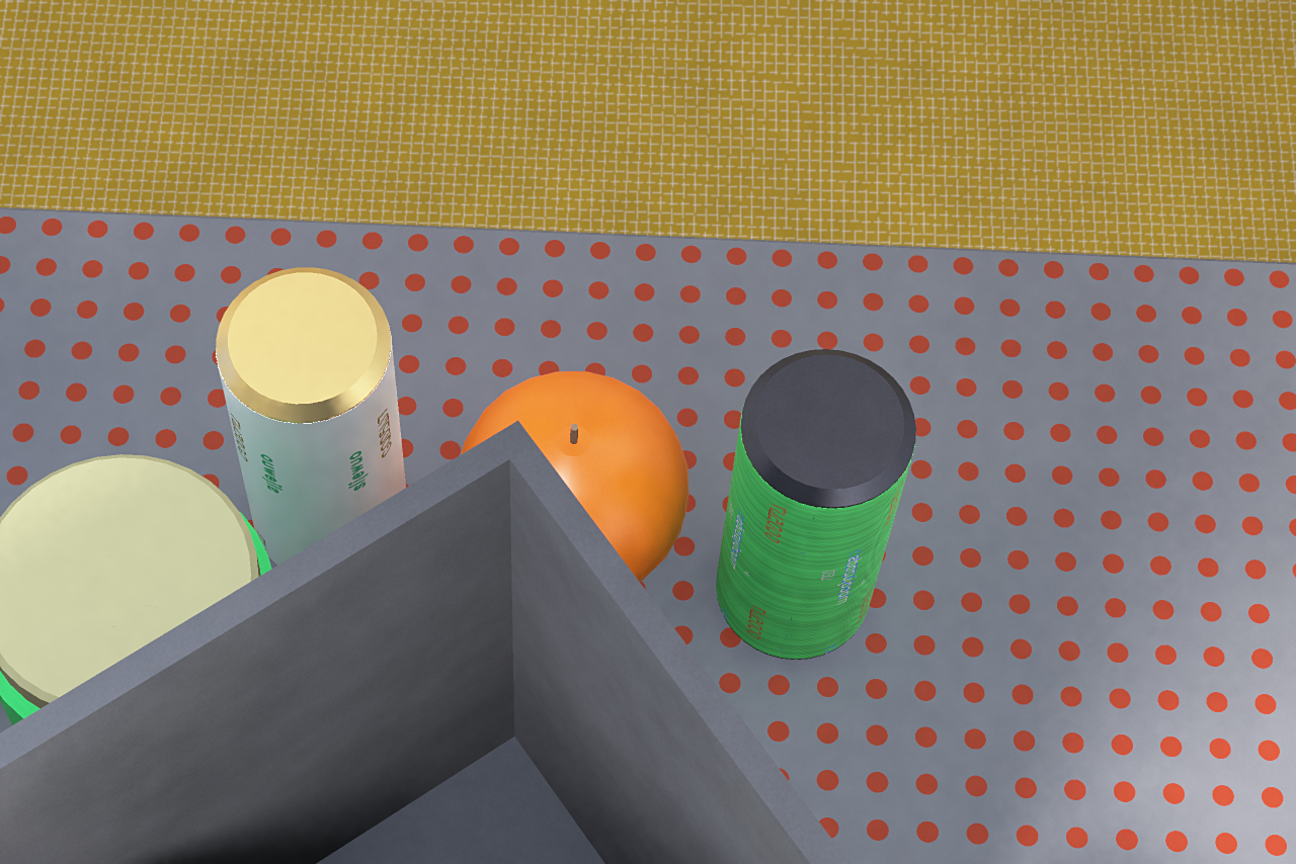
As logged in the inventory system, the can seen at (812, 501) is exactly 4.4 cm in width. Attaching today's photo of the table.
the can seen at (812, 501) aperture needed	4.4 cm.
